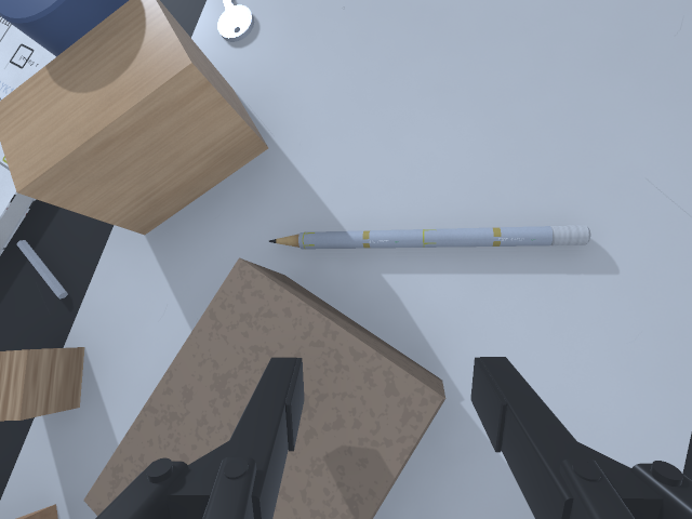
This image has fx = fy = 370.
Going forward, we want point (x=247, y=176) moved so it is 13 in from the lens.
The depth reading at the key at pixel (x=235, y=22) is 9 in.
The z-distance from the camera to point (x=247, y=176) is 8 in.
